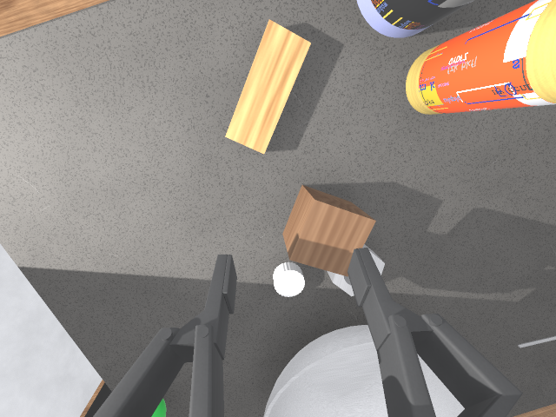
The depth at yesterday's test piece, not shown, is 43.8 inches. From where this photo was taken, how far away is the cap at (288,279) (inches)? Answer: 8
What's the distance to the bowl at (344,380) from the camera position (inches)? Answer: 10.1
